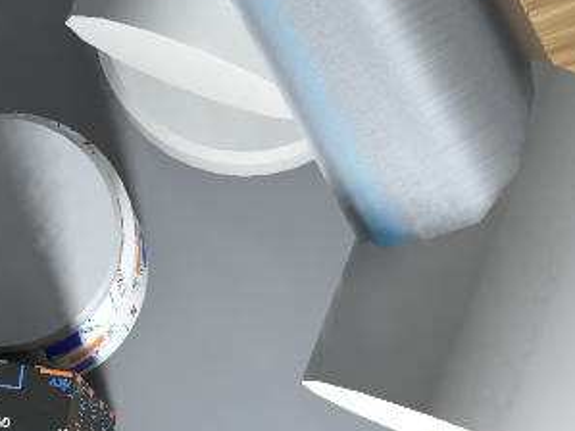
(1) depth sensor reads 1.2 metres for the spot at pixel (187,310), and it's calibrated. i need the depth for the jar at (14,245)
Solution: 1.08 metres.
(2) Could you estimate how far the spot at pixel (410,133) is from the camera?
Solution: 0.79 metres.
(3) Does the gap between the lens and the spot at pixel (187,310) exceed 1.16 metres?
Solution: Yes.
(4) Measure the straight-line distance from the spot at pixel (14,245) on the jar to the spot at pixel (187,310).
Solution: 0.14 metres.
